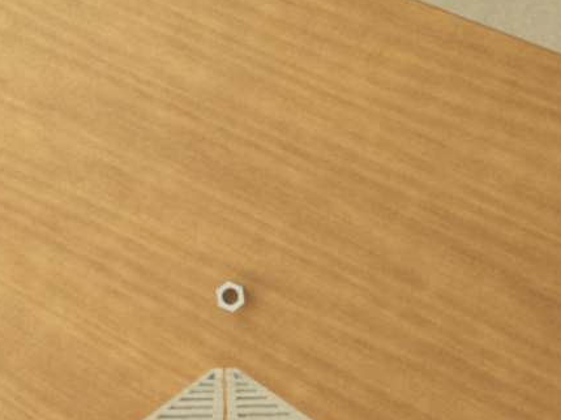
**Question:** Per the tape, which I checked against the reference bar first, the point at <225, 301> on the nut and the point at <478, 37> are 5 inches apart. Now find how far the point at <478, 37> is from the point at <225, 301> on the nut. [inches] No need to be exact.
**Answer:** 5 inches

